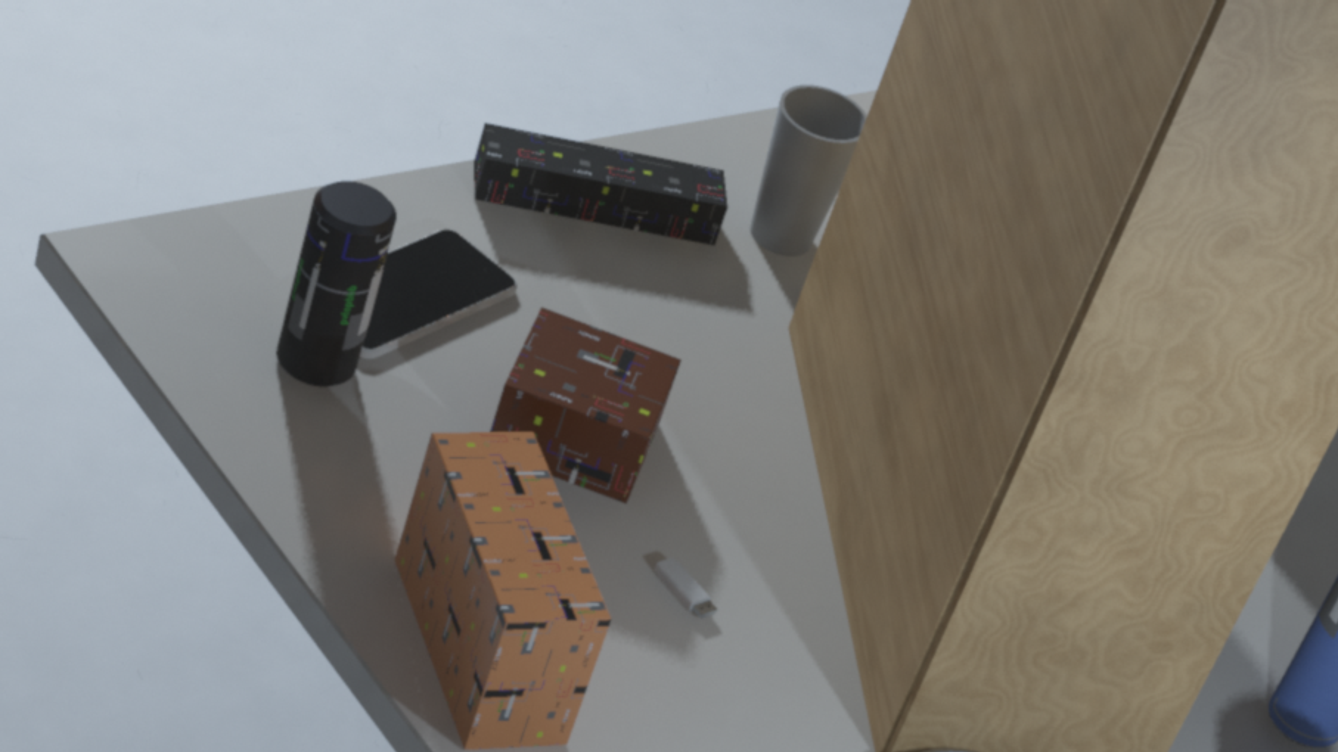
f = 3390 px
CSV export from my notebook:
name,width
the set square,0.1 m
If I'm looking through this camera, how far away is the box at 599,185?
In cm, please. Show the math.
Actual span ≈ 5.4 cm
Opposite edges: (593, 221), (607, 148)
Span in the image = √((607 - 593)² + (221 - 148)²) = 74 px
Distance from the camera = focal length × actual span / span in the image = 3390 × 5.4 / 74 = 247.4 cm
